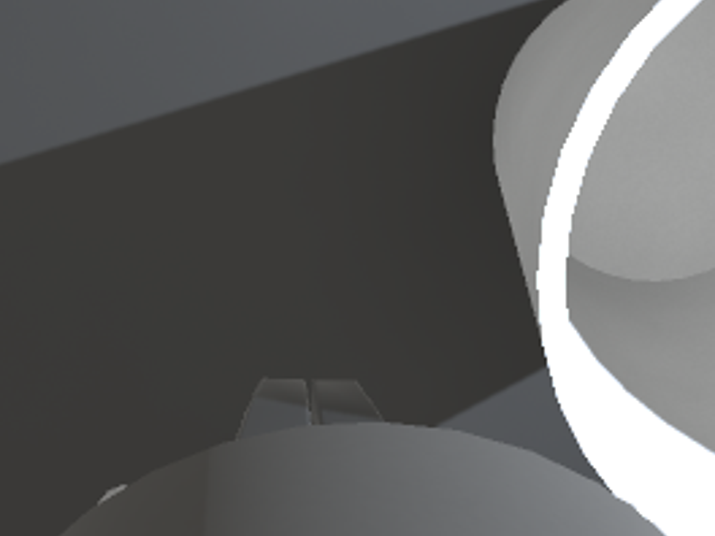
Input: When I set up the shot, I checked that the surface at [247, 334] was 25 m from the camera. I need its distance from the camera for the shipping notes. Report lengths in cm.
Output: Roughly 24.8 cm. The 25 m figure must have the wrong number or unit.
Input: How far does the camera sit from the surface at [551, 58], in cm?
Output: about 19.3 cm
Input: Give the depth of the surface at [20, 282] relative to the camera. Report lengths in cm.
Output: about 24.2 cm
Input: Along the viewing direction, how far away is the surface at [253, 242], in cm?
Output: about 24.4 cm
